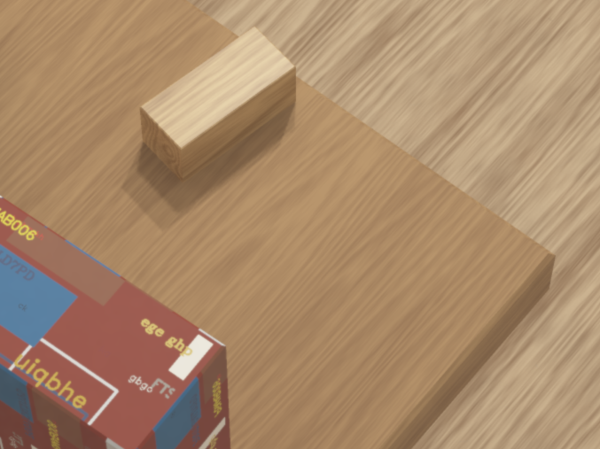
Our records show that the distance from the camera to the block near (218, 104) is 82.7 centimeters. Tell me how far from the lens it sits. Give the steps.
Distance ~ 82.7 cm, as given
No estimate is needed, so the answer is 82.7 cm.
